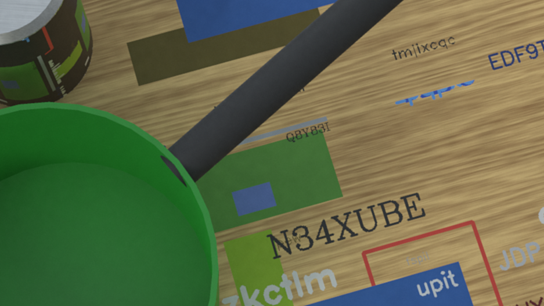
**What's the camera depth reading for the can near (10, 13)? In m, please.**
The can near (10, 13) sits about 0.664m away.

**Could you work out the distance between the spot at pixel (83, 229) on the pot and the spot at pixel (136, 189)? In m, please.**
roughly 0.037m

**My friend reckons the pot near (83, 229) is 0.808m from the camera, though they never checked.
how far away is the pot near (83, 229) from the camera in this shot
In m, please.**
Close to 0.743m.

